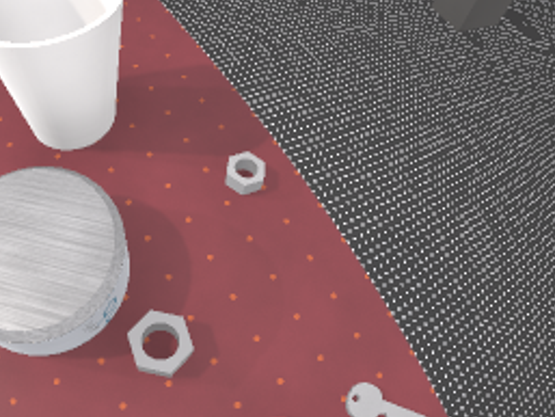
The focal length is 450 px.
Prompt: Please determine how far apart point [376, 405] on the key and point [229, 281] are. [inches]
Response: around 3.7in

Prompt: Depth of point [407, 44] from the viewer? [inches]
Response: around 61.7in

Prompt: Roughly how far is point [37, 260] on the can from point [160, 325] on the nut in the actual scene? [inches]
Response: around 2.4in

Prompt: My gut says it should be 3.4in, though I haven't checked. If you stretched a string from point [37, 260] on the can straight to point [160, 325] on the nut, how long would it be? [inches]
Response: around 2.4in

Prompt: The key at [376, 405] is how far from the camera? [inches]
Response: around 7.9in

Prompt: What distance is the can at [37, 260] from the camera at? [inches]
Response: around 6.5in

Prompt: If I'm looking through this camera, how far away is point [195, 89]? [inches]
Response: around 10.8in

